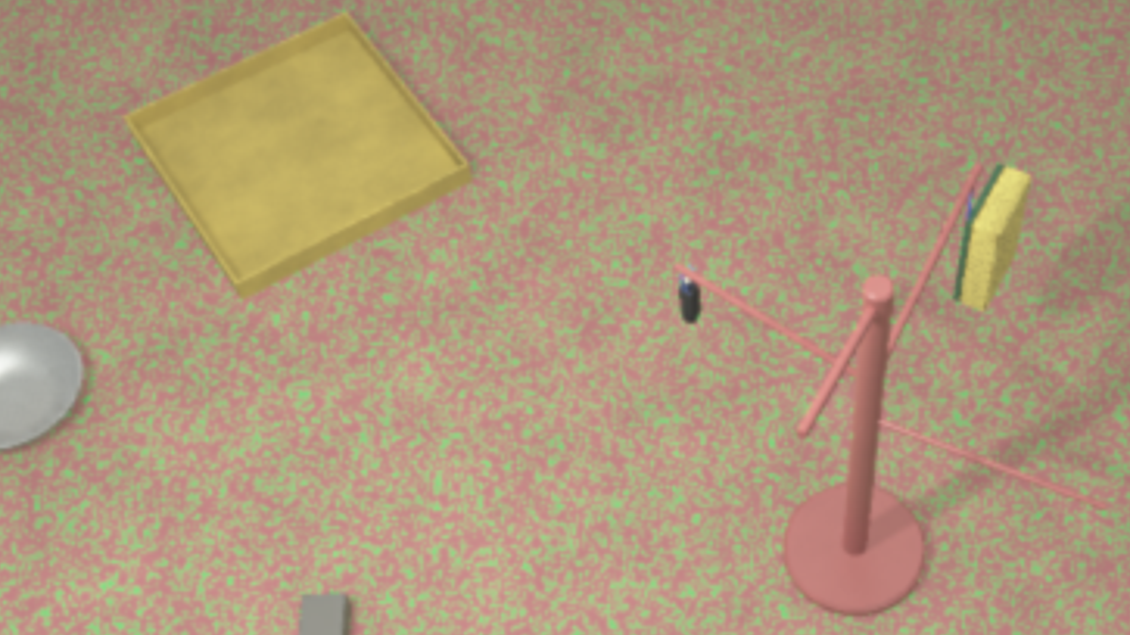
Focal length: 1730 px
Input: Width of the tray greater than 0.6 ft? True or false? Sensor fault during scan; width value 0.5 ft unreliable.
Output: True.
